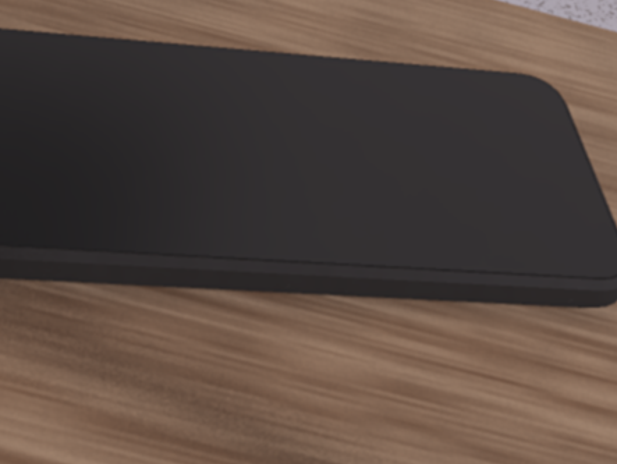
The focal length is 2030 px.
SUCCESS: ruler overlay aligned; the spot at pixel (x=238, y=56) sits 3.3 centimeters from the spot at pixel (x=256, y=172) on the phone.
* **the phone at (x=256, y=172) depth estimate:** 35.9 centimeters
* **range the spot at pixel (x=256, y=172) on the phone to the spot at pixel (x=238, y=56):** 3.3 centimeters
